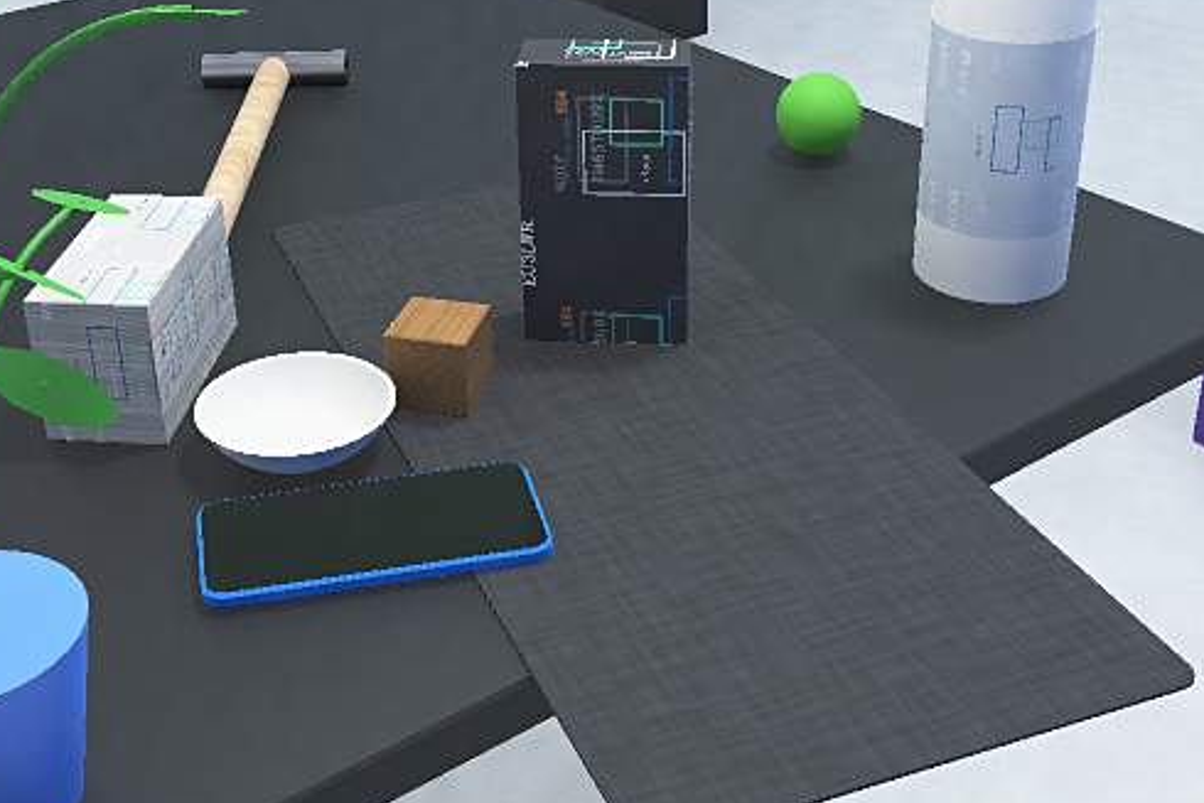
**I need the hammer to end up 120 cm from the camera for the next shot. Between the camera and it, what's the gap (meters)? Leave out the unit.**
1.232

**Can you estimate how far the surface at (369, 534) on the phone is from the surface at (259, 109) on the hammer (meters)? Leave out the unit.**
0.518

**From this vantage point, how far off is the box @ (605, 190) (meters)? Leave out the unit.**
0.913

